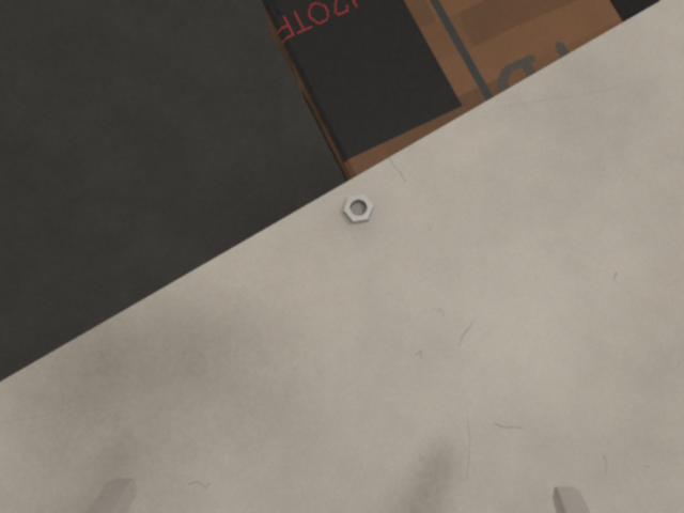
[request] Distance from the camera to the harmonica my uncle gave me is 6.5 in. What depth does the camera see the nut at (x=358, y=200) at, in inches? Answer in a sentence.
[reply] It's roughly 8.2 in from the lens.
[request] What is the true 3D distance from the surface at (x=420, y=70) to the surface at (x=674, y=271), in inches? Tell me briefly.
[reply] roughly 4.9 in
